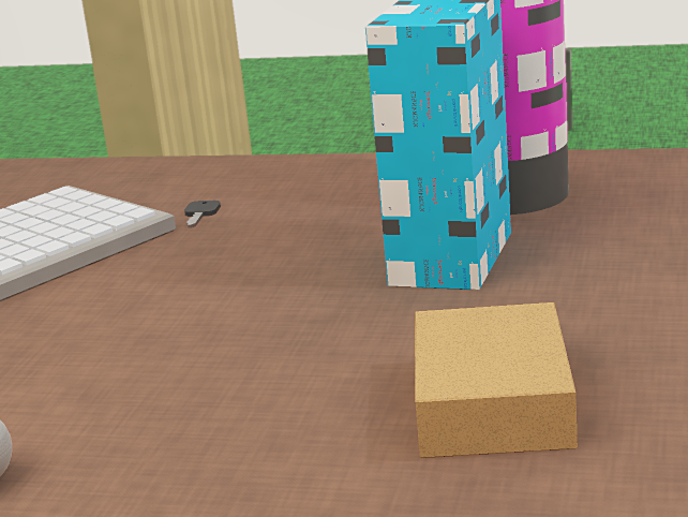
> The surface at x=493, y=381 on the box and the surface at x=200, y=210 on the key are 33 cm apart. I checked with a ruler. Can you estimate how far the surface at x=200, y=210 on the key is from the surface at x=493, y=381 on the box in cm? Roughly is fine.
33 cm.
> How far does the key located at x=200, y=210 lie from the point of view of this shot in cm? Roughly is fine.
81 cm.
